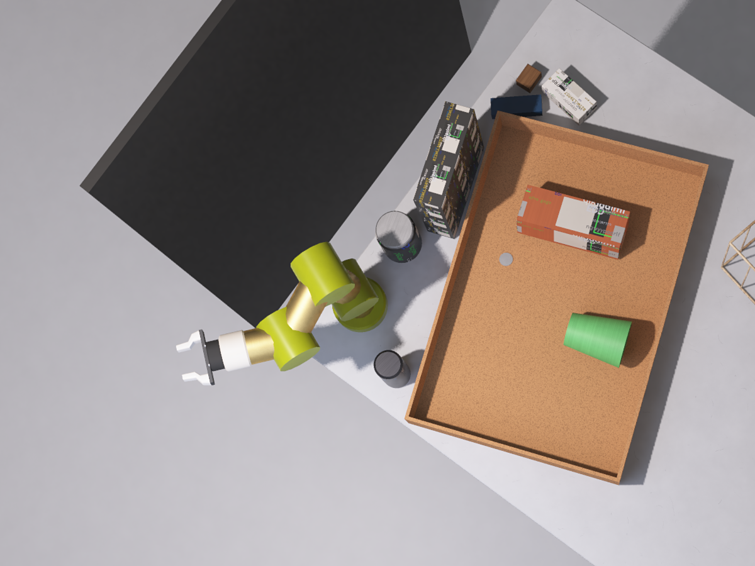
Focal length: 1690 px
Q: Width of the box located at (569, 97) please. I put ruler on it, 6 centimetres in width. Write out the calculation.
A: Physical size = 6.0 cm, as given
So the width is 6.0 cm.
